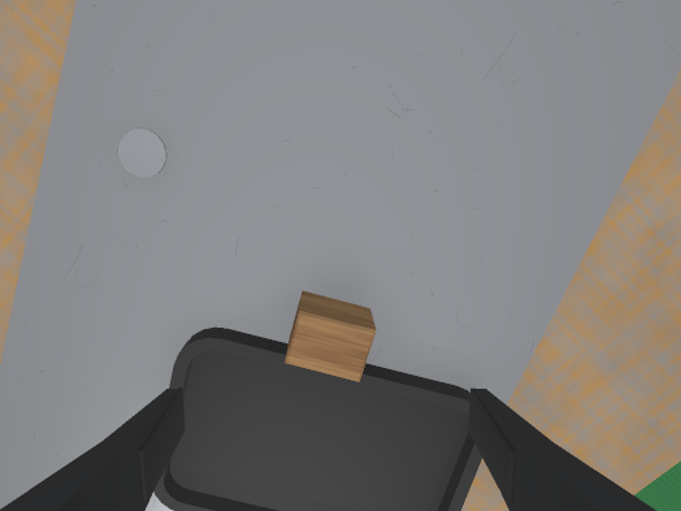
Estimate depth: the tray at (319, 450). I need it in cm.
26.8 cm.
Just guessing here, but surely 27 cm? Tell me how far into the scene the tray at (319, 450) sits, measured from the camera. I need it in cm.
26.8 cm.
